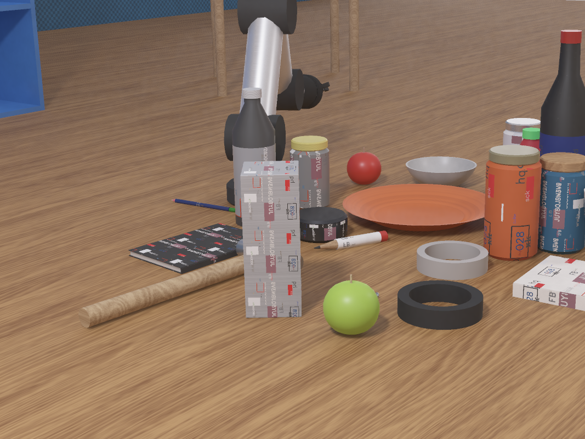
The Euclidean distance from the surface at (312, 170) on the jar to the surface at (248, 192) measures 47.7 cm.
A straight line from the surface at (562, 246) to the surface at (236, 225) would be 51 cm long.
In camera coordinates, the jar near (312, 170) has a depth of 162.3 cm.
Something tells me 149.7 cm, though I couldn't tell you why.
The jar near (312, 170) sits 162.3 cm from the camera.
